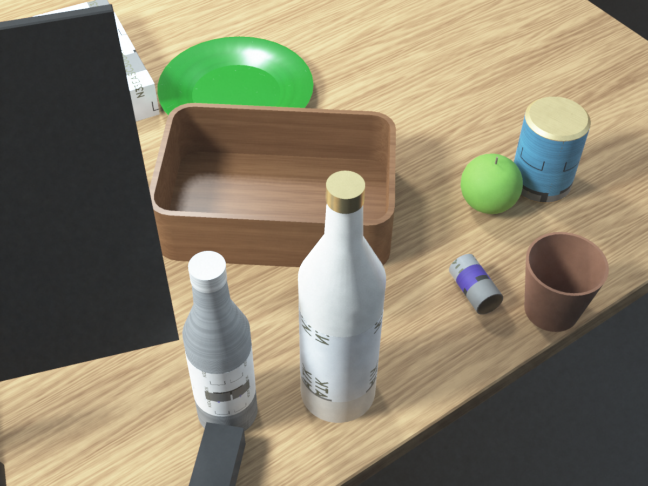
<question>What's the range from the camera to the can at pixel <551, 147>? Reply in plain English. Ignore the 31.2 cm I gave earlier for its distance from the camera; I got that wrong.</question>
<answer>About 102.9 cm.</answer>
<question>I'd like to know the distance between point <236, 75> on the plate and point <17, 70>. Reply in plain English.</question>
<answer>Around 66.4 cm.</answer>
